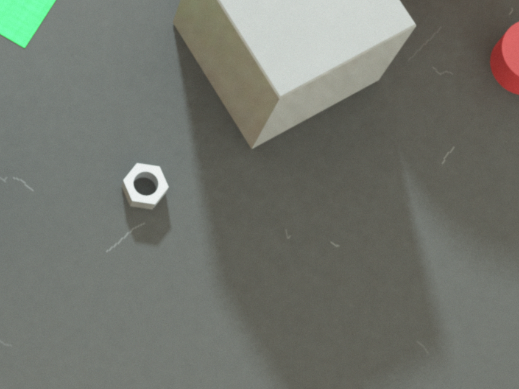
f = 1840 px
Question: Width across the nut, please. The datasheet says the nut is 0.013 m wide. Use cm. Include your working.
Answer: Physical size ≈ 1.3 cm (your figure)
Answer: 1.3 cm
